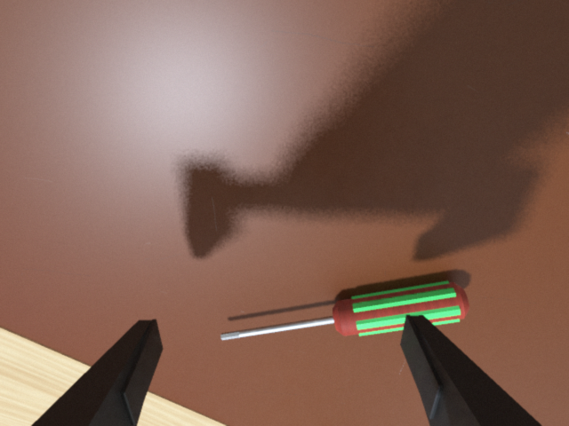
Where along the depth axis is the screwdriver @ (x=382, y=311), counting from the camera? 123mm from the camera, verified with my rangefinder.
The screwdriver @ (x=382, y=311) has a depth from the camera of 123mm.
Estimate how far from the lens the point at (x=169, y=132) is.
The point at (x=169, y=132) has a depth from the camera of 93mm.
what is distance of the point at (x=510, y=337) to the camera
The camera sees the point at (x=510, y=337) at a depth of 150mm.
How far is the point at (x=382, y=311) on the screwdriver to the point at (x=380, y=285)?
In the real scene, the point at (x=382, y=311) on the screwdriver and the point at (x=380, y=285) are separated by 11mm, point to point.
